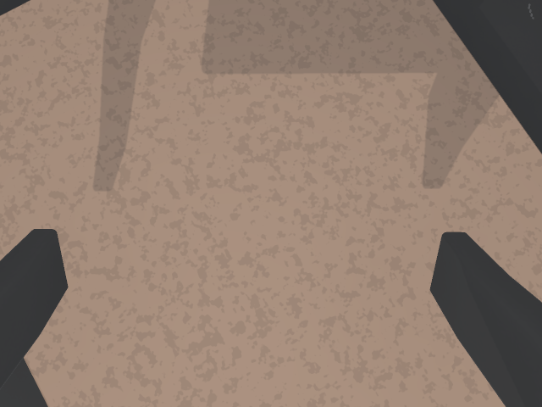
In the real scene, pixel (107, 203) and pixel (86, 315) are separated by 3.4cm, point to point.
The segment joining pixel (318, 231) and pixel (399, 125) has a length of 4.3cm.
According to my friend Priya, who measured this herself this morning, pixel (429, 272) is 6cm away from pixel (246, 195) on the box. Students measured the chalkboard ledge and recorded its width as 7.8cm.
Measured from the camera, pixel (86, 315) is 13.5cm away.
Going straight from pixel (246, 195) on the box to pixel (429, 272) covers 6cm.
